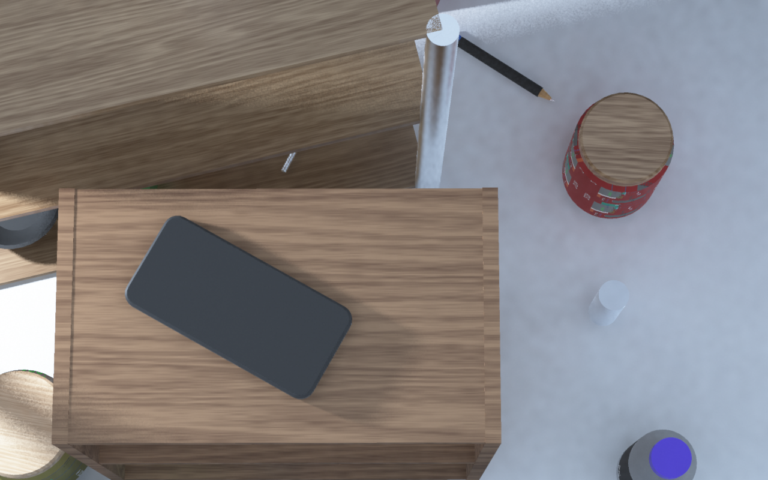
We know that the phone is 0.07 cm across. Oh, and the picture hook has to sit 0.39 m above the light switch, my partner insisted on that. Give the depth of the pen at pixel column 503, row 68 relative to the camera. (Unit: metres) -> 1.7 m
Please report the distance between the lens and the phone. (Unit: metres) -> 1.34 m
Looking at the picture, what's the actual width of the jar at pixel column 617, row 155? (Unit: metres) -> 0.08 m
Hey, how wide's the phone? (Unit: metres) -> It looks closer to 0.07 m, so I'd double-check that 0.07 cm.
